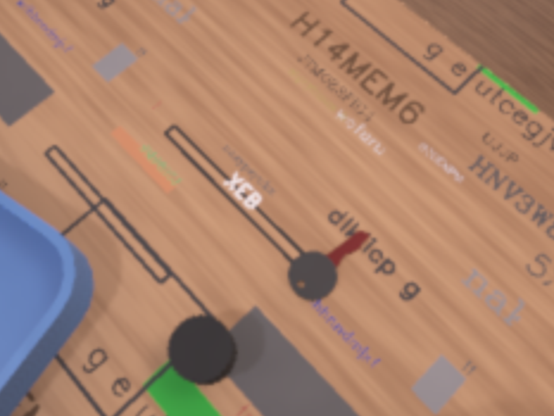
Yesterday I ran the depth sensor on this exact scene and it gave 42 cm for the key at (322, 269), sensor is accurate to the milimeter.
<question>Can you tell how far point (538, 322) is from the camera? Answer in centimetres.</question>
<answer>40.9</answer>
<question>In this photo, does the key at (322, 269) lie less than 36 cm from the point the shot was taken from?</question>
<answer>No</answer>
